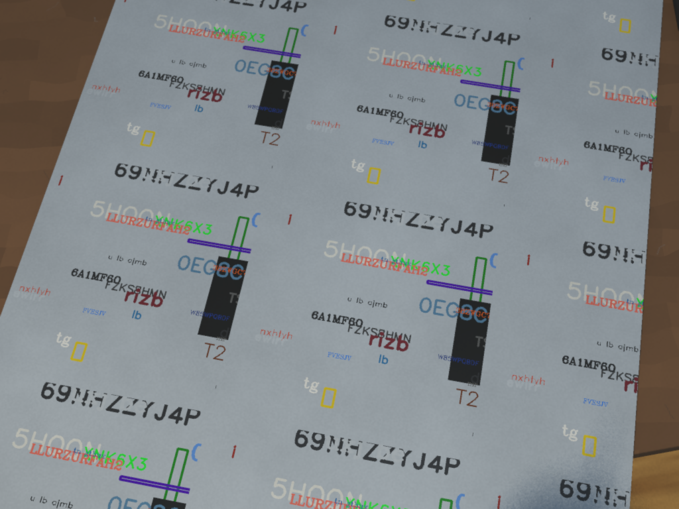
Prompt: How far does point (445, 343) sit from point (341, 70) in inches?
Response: 4.5 in

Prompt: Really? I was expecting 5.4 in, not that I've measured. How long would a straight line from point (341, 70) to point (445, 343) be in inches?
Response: 4.5 in

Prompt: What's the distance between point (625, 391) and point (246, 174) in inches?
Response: 5.9 in

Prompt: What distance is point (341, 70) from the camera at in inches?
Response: 14.6 in

